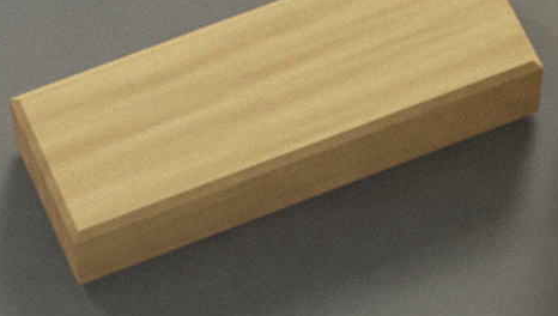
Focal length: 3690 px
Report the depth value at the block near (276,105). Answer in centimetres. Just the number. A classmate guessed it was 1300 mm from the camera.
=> 67.5
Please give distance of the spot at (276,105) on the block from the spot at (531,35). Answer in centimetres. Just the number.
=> 5.9
